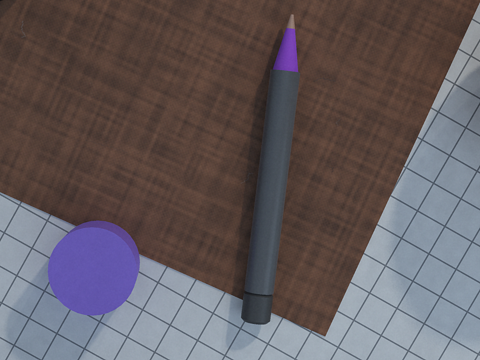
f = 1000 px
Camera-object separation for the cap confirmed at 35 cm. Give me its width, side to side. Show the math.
Depth ≈ 35.0 cm (your figure)
Edges: (61, 302), (129, 234)
Span in pixels = √((129 - 61)² + (302 - 234)²) = 96 px
Actual span = depth · span in pixels / focal length = 35.0 · 96 / 1000 = 3.4 cm
